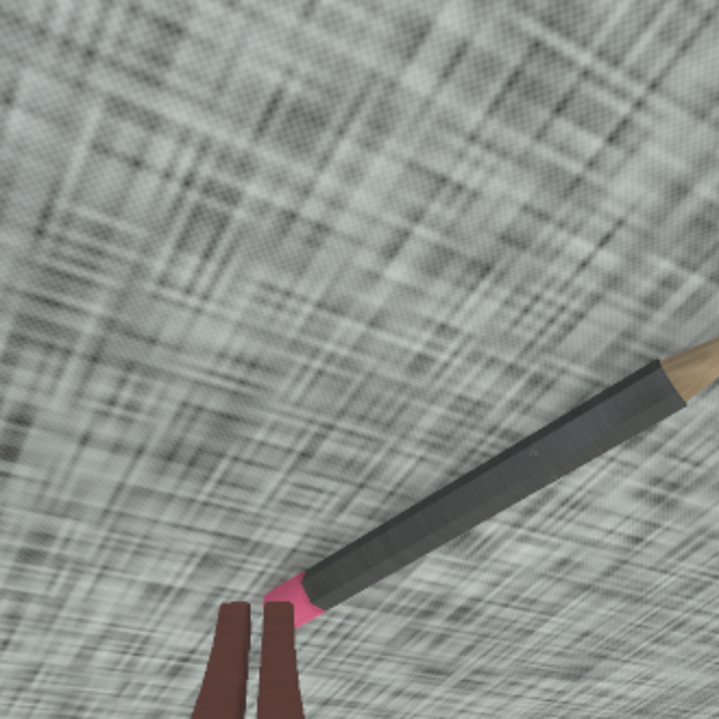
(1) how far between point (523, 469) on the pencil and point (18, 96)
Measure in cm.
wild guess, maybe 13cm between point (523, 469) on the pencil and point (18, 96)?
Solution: around 11.2 centimetres
